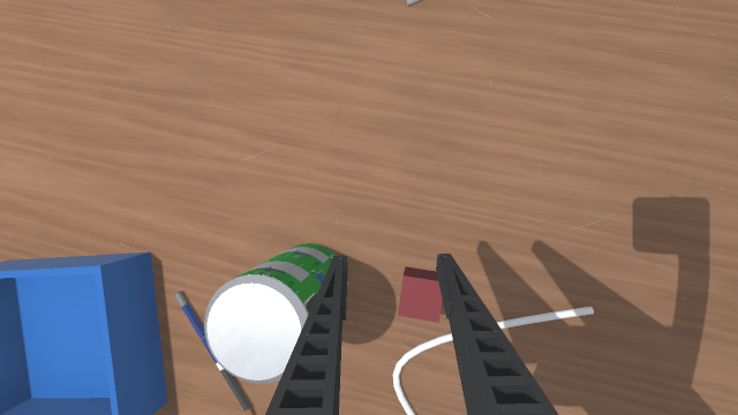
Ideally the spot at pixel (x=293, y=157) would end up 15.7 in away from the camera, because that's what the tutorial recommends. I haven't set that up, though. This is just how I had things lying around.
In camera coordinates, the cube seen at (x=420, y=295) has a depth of 12.3 in.
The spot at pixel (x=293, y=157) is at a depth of 13.8 in.
